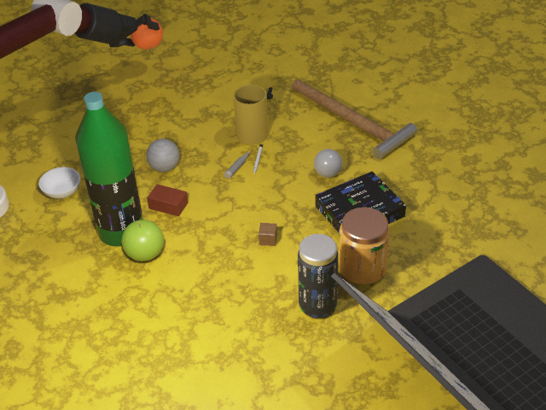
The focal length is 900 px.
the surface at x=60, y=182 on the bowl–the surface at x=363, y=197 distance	60 centimetres
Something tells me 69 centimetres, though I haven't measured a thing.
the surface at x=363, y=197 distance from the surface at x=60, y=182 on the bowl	60 centimetres
